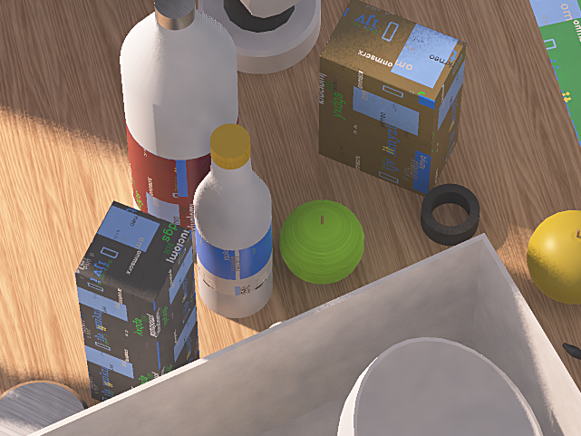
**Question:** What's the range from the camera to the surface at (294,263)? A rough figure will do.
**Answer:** roughly 249 cm

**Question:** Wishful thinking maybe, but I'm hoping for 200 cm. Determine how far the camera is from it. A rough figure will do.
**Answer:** roughly 249 cm

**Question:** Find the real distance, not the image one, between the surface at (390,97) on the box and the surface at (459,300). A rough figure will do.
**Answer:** roughly 17 cm

